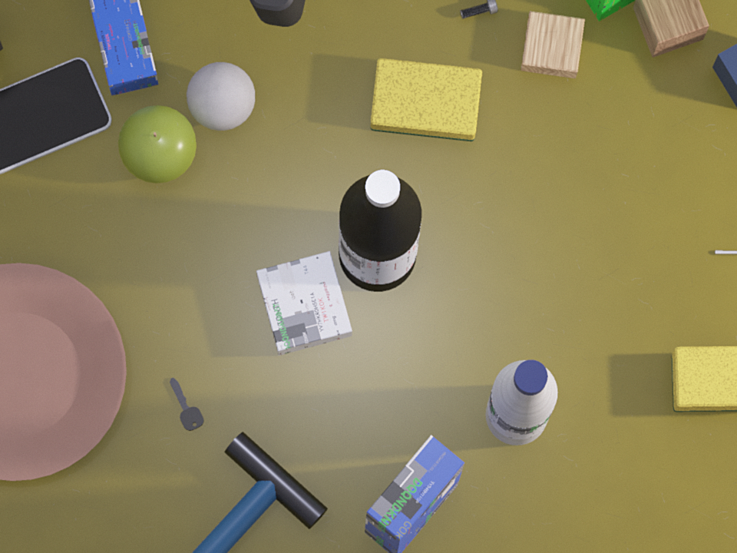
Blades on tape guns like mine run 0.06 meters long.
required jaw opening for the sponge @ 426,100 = 0.07 meters
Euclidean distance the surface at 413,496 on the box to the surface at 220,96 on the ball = 0.45 meters
